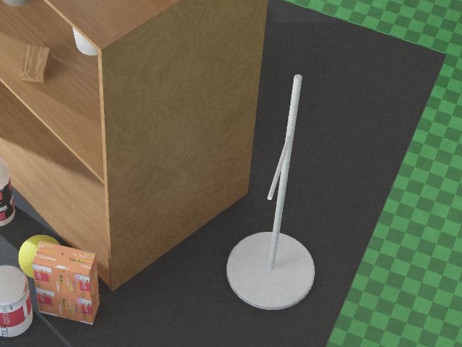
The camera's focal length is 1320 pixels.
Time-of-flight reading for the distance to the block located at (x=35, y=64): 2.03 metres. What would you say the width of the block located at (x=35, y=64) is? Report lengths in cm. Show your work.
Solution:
Distance from the camera = 203.0 cm (given)
Edges: (22, 60), (47, 67)
Size in pixels = sqrt((47 - 22)**2 + (67 - 60)**2) = 26 px
Physical size = distance from the camera * size in pixels / focal length = 203.0 * 26 / 1320 = 4.0 cm
